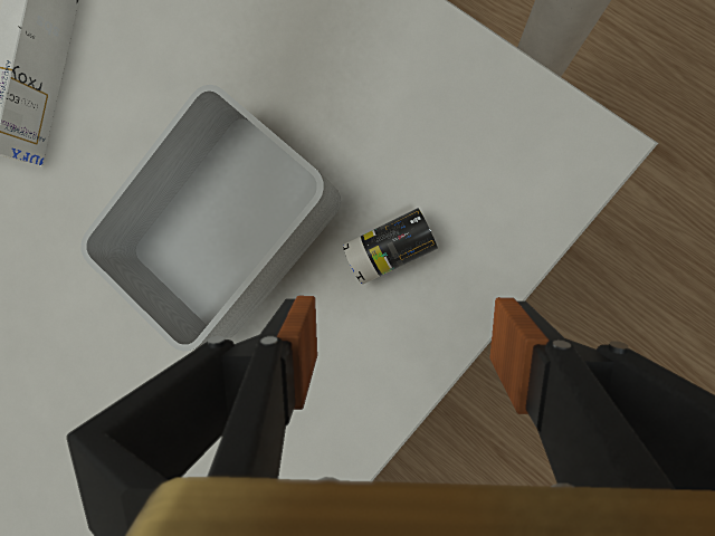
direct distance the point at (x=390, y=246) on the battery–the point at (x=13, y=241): 13.5 inches
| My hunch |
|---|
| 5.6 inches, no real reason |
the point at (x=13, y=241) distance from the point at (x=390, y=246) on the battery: 13.5 inches
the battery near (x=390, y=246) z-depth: 11.9 inches
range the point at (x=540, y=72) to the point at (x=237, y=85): 9.3 inches
